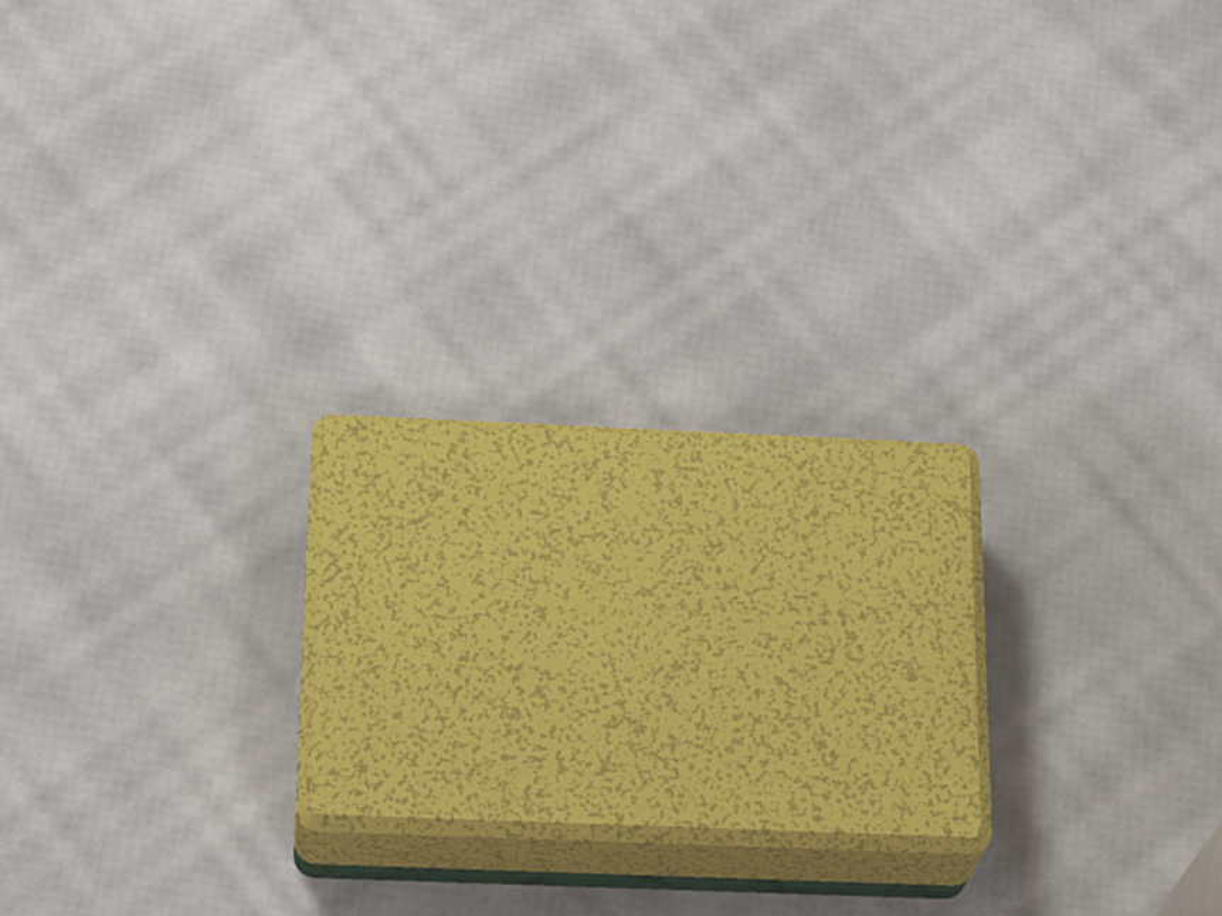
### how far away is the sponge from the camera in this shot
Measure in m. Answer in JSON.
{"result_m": 0.573}

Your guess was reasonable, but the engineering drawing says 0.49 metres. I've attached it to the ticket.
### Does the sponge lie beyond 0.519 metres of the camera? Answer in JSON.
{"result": false}

